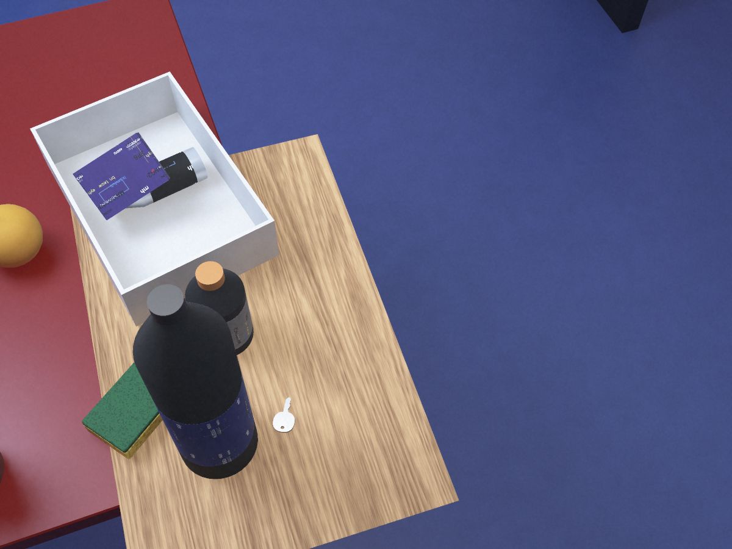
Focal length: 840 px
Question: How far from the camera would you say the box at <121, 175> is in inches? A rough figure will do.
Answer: 41 inches, roughly.

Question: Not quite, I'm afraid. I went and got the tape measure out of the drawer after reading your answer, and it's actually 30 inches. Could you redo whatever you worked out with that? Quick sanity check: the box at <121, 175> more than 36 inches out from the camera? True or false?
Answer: false

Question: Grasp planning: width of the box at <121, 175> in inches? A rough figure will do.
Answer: 3 inches

